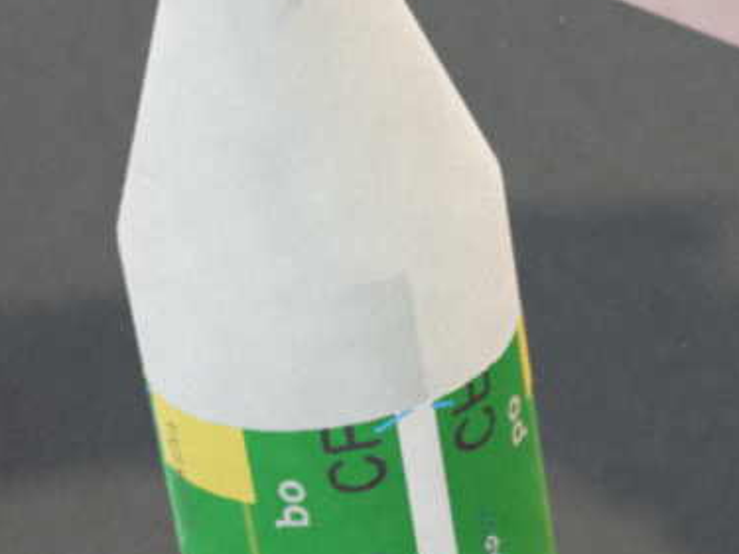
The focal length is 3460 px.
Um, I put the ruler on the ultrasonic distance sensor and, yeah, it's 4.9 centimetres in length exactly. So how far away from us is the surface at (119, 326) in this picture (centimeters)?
80.3 centimetres
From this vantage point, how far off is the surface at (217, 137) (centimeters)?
50.8 centimetres
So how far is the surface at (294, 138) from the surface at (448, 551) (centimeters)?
7.2 centimetres
